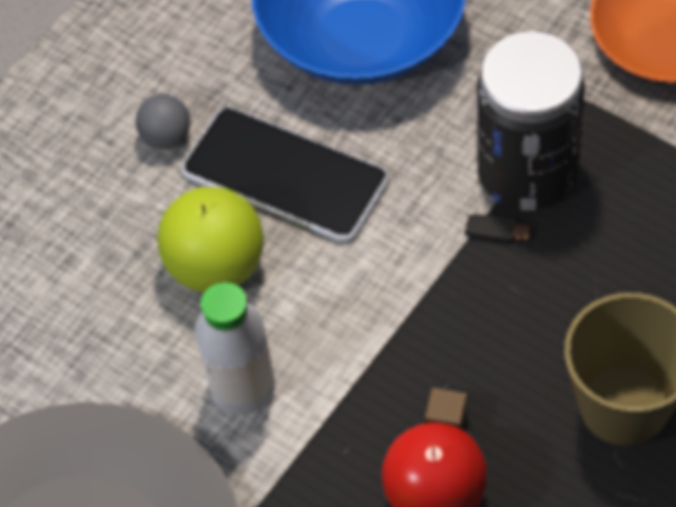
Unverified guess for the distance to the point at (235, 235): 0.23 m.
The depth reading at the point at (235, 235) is 1.34 m.
